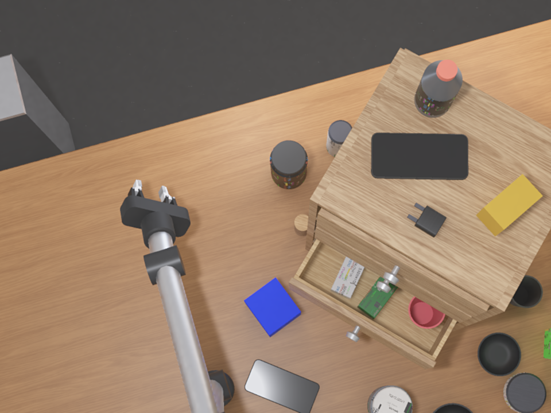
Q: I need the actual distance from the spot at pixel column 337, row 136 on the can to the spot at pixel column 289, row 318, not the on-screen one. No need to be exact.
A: 0.4 m
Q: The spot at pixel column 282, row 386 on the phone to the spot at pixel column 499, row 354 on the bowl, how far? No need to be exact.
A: 0.5 m
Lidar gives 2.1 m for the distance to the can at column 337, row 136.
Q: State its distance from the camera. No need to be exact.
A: 2.1 m
